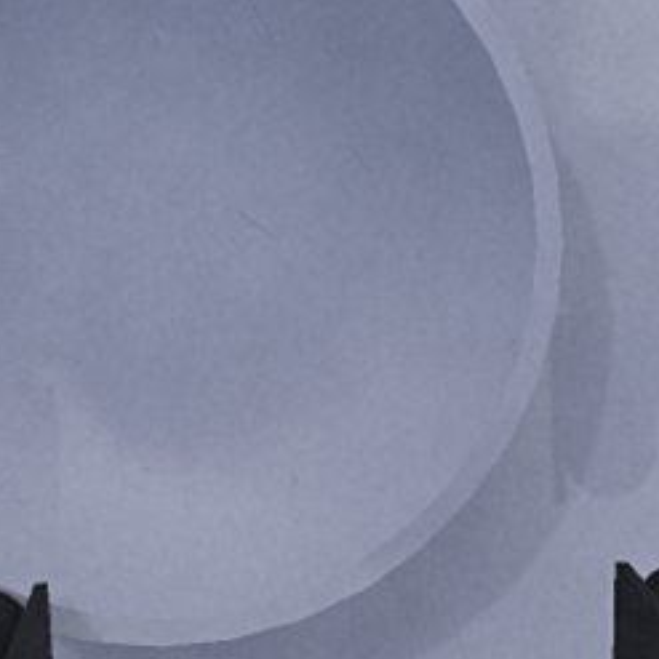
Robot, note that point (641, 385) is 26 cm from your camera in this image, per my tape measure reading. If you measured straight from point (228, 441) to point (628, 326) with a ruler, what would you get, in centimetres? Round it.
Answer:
8 cm
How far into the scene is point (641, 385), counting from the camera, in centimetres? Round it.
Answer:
26 cm
